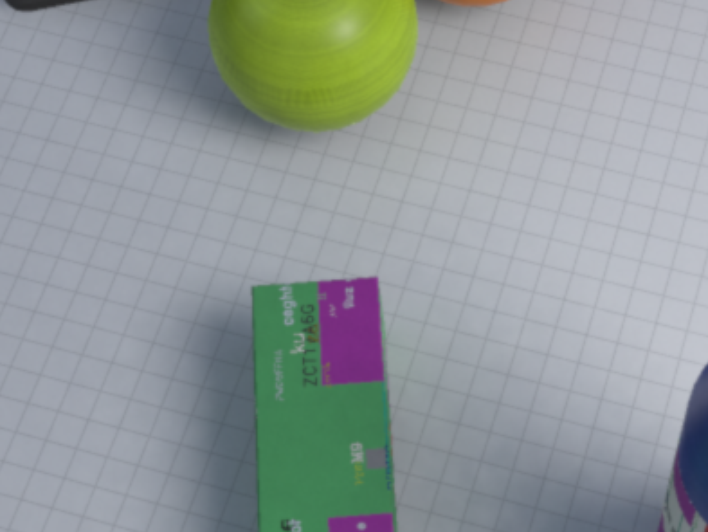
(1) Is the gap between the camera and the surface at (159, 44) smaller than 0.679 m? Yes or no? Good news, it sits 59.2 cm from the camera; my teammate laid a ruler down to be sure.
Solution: Yes
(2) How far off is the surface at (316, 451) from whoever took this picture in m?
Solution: 0.486 m.
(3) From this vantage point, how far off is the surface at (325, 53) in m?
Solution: Depth: 0.526 m.
